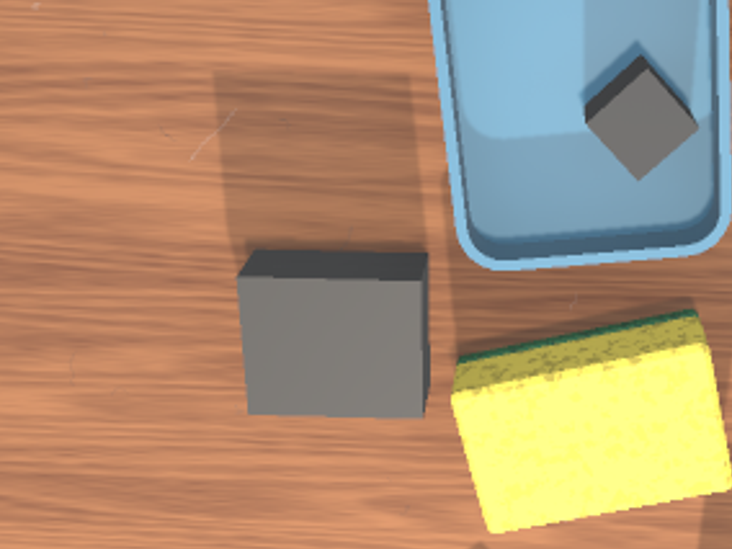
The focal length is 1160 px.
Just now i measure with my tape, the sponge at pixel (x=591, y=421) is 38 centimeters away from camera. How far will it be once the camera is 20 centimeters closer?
18 centimeters
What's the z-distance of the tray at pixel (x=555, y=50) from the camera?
37 centimeters
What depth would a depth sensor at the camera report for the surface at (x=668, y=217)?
38.3 centimeters
